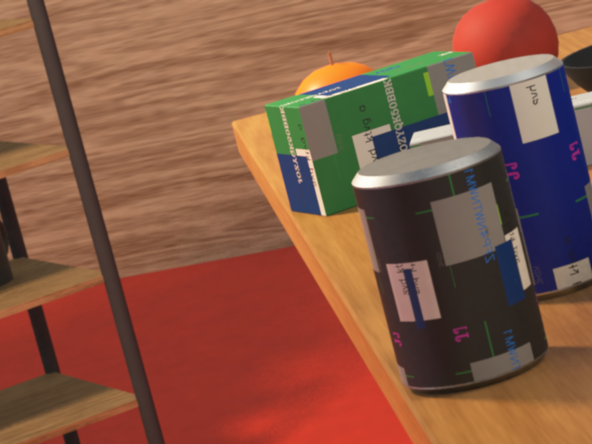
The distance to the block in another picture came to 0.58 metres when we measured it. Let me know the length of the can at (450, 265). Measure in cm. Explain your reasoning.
Depth ≈ 129.4 cm
Edges: (421, 146), (481, 387)
Apparent size = sqrt((481 - 421)^2 + (387 - 146)^2) = 248 px
Focal length ≈ 2680 px
Real size = depth * apparent size / focal length = 129.4 * 248 / 2680 = 12.0 cm
